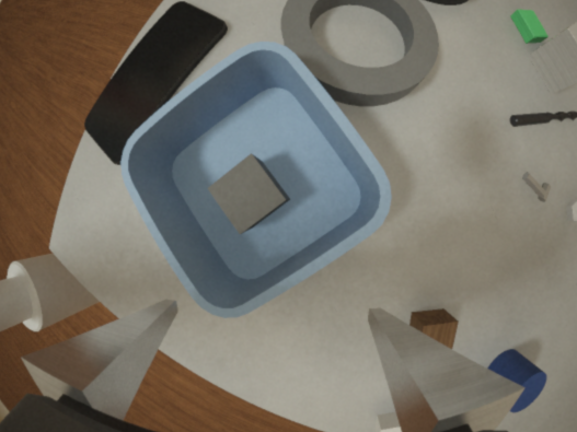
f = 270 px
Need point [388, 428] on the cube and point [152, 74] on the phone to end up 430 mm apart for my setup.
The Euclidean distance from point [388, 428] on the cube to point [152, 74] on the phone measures 357 mm.
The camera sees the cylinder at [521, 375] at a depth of 137 mm.
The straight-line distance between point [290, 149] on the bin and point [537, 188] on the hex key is 211 mm.
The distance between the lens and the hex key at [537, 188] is 157 mm.
